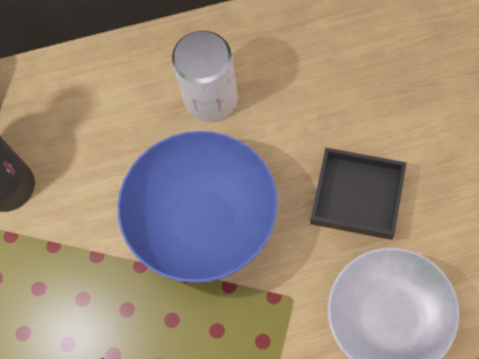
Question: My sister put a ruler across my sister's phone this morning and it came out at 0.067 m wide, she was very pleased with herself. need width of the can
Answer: Close to 0.071 m.

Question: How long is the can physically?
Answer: That's around 0.121 m.

